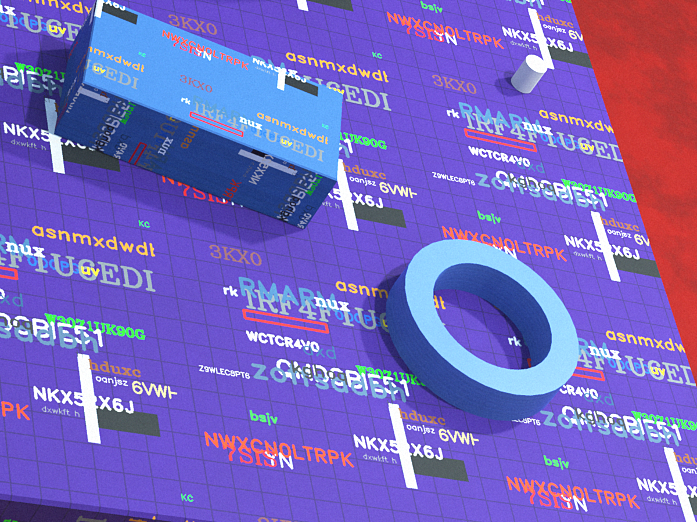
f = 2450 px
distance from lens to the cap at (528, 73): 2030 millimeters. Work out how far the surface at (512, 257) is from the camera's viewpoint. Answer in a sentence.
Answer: The distance from the camera to the surface at (512, 257) is 1847 millimeters.
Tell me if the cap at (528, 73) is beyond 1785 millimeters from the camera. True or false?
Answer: True.
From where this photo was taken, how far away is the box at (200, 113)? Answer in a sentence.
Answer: The camera sees the box at (200, 113) at a depth of 1750 millimeters.
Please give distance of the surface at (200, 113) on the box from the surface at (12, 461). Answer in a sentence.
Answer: Taking depth into account, the surface at (200, 113) on the box and the surface at (12, 461) are 329 millimeters apart.
